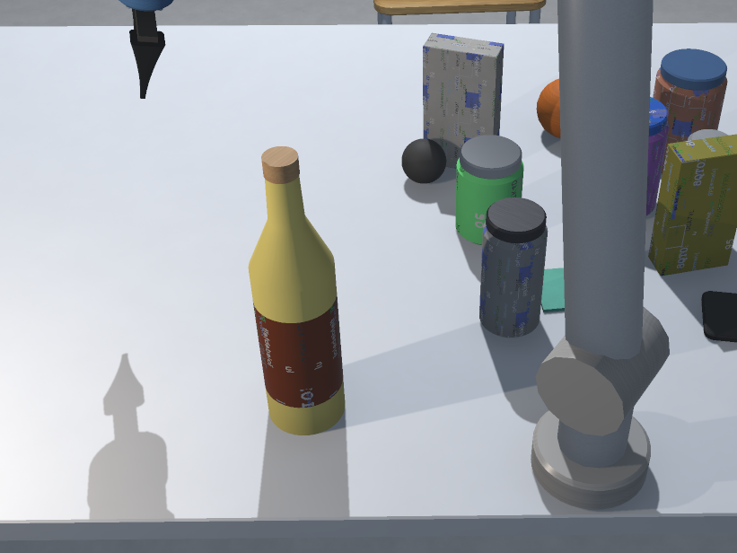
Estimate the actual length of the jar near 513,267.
0.151 m.
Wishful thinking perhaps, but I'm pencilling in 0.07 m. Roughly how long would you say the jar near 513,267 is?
0.151 m.
